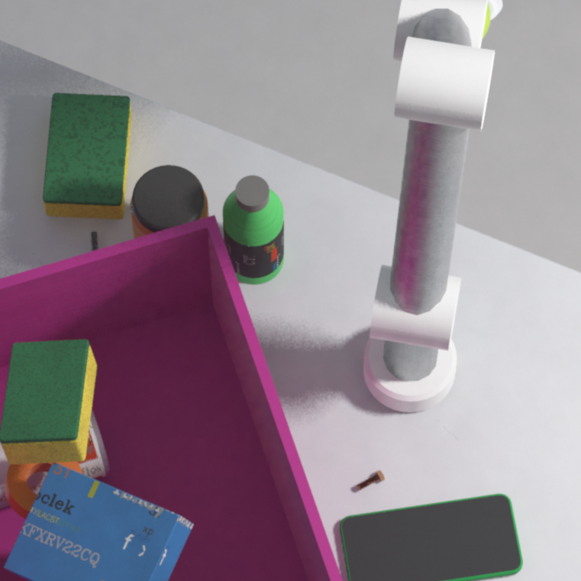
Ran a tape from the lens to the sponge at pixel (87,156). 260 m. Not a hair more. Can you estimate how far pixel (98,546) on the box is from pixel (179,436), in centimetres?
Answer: About 22 centimeters apart.
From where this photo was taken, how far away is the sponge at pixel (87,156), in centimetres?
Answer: That 260 m doesn't fit this picture. I'd estimate 262 centimeters.
